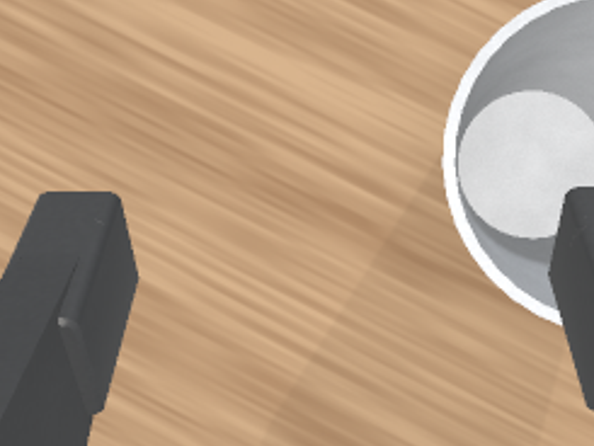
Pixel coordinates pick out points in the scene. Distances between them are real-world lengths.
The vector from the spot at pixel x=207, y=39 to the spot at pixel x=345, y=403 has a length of 15 centimeters.
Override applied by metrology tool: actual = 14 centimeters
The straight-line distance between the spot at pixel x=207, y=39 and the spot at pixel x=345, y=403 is 14 centimeters.
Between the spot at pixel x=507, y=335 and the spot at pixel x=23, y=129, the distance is 19 centimeters.
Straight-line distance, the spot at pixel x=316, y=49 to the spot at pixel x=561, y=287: 21 centimeters.
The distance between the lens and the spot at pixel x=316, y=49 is 28 centimeters.
